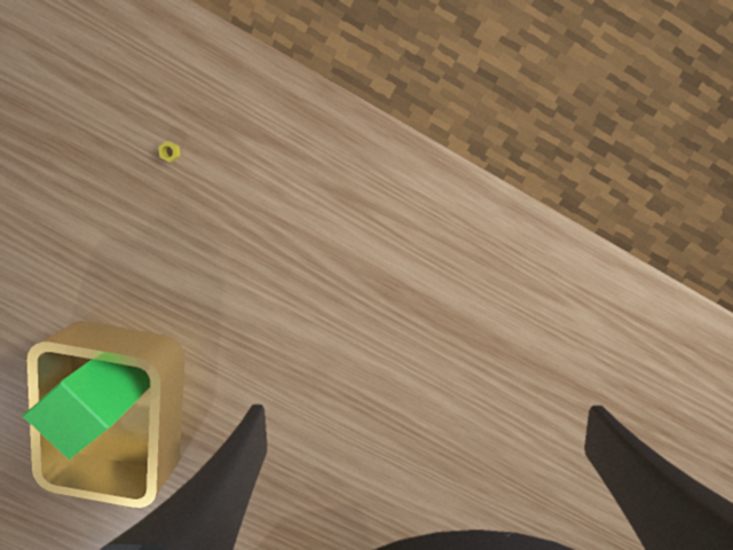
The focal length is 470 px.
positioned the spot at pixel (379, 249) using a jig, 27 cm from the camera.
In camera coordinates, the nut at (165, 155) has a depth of 26 cm.
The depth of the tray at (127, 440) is 31.2 cm.
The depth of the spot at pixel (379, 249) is 27 cm.
